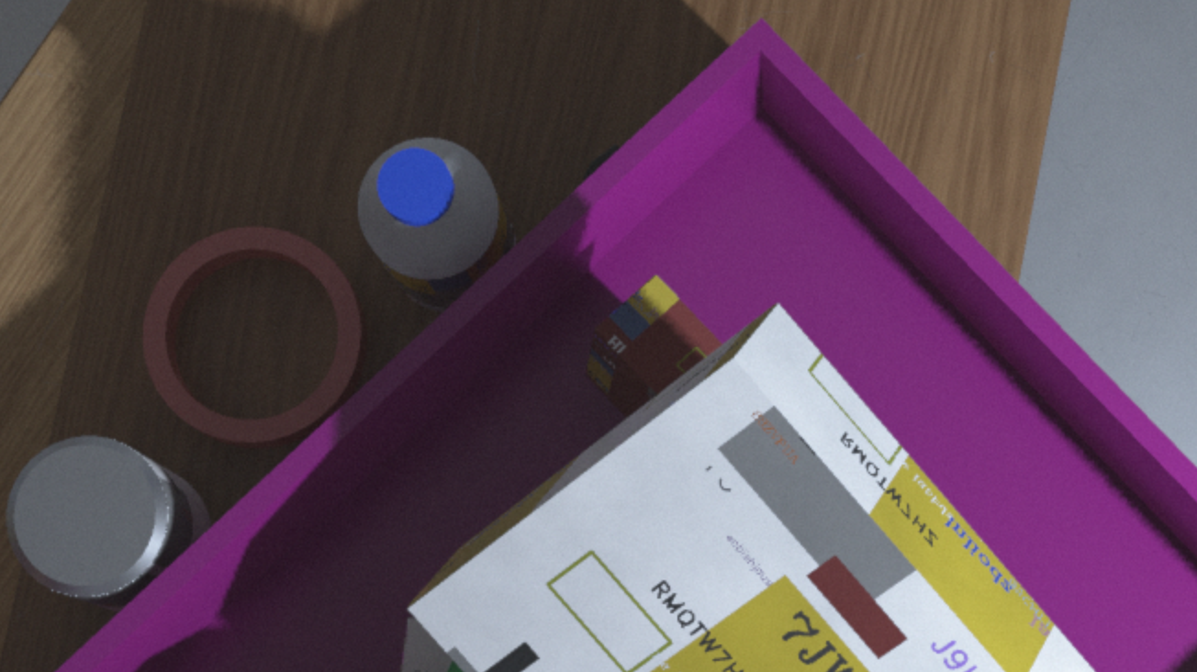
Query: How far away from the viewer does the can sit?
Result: 1.45 meters
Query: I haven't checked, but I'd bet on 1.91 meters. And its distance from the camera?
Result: 1.45 meters
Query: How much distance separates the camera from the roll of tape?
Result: 1.57 meters
